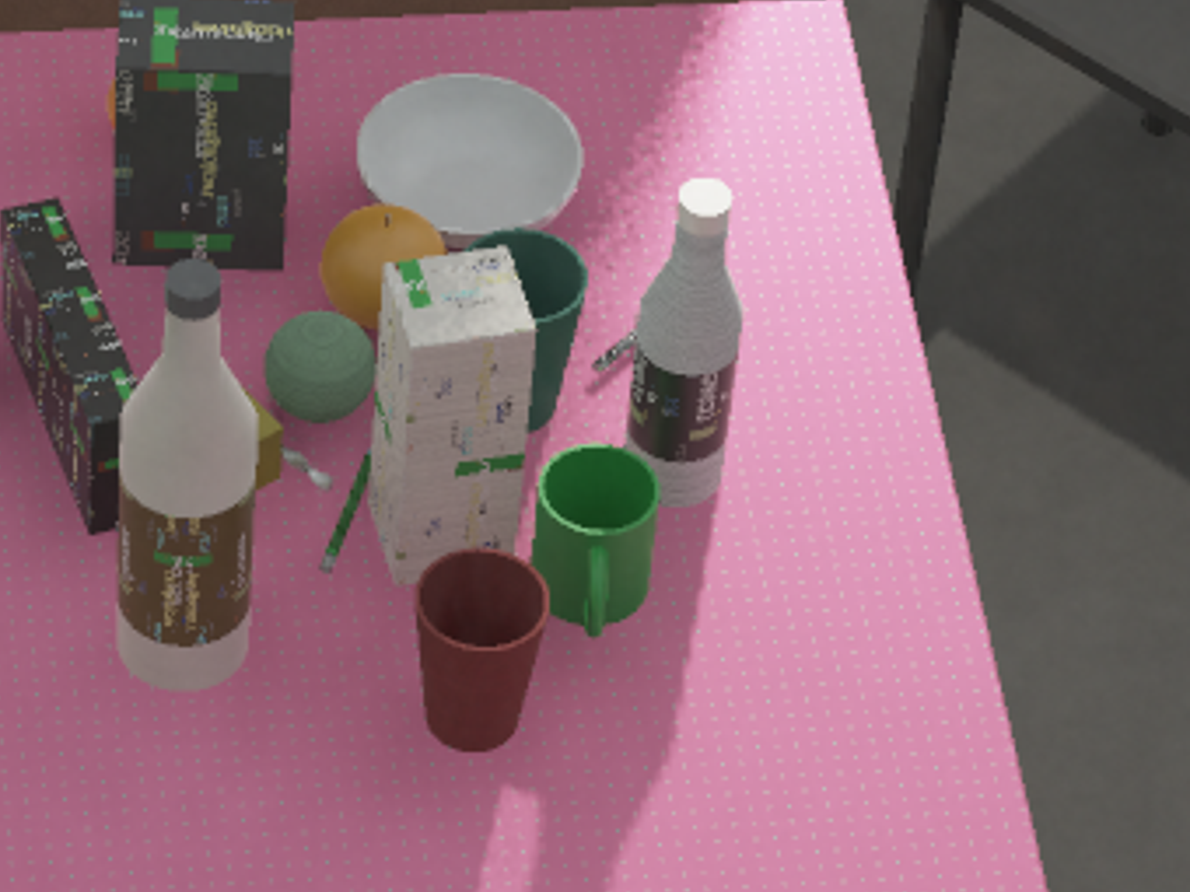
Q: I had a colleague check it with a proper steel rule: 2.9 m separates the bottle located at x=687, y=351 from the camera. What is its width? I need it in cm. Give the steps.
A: Depth: about 290.0 cm (given)
Edge pixels: (639, 336), (736, 348)
Span in pixels = sqrt((736 - 639)^2 + (348 - 336)^2) = 98 px
Focal length: about 5720 px
Real span = depth * span in pixels / focal length = 290.0 * 98 / 5720 = 5.0 cm
